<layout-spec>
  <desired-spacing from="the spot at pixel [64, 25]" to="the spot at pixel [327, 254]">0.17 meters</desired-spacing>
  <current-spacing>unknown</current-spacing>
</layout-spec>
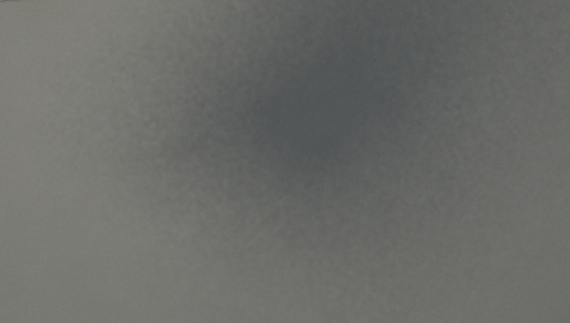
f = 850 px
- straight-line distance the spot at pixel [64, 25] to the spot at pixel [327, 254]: 0.19 meters.
